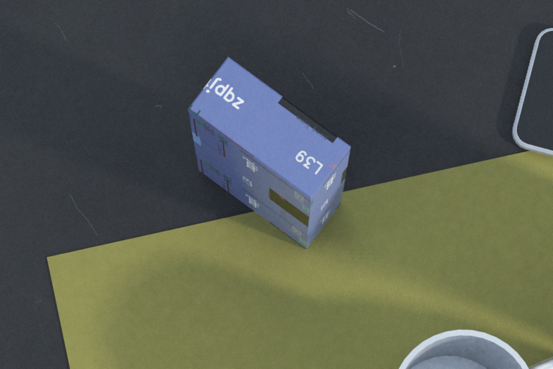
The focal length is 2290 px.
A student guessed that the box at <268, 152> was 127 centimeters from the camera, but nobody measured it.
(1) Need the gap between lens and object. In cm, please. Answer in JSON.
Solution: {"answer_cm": 117.5}
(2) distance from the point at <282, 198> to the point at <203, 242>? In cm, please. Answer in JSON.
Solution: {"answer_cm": 12.4}
